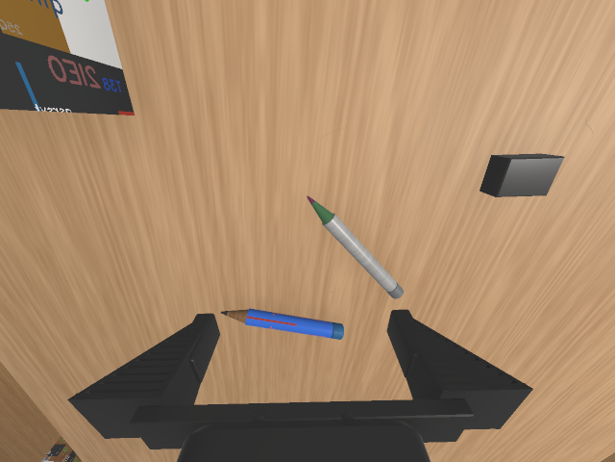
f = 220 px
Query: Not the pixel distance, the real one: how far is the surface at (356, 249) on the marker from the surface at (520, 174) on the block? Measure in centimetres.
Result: 11.2
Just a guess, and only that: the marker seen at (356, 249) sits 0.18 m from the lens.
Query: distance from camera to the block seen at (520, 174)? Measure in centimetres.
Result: 13.7
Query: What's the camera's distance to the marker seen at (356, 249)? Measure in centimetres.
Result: 16.4
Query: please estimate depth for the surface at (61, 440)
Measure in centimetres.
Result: 127.1
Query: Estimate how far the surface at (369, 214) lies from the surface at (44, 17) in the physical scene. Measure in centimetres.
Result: 18.3
